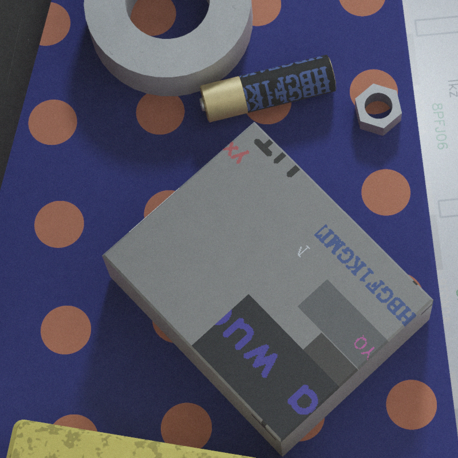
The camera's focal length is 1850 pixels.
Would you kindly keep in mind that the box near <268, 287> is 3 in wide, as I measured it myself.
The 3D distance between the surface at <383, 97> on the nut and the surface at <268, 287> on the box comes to 3 in.
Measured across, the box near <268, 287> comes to 3 in.
